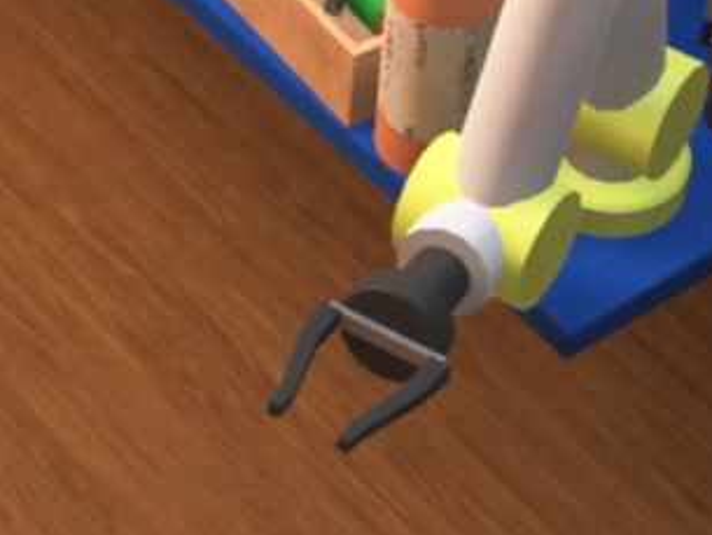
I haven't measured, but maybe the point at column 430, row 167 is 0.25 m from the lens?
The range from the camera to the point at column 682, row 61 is 2.47 m.
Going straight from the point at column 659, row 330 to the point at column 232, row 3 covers 0.84 m.
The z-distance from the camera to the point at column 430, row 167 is 2.39 m.
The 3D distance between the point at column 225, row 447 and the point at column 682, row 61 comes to 0.9 m.
